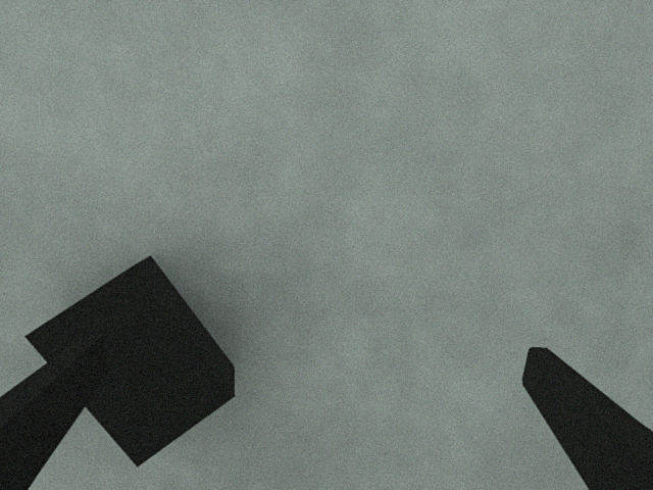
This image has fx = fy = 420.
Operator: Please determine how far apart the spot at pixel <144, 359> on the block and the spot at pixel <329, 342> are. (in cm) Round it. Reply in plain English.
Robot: Measured point to point, the spot at pixel <144, 359> on the block and the spot at pixel <329, 342> are 6 cm apart.
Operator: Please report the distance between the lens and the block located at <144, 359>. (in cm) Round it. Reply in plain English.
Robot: The block located at <144, 359> sits 12 cm from the camera.
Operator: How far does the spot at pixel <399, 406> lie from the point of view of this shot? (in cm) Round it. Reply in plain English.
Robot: Measured from the camera, the spot at pixel <399, 406> is 16 cm away.
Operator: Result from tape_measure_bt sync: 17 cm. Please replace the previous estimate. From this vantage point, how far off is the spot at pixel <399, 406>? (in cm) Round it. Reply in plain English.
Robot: Measured from the camera, the spot at pixel <399, 406> is 17 cm away.
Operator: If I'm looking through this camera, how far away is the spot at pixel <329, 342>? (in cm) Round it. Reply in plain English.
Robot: The range from the camera to the spot at pixel <329, 342> is 16 cm.
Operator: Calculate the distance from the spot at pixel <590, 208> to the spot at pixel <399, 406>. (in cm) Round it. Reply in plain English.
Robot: A straight line from the spot at pixel <590, 208> to the spot at pixel <399, 406> would be 12 cm long.
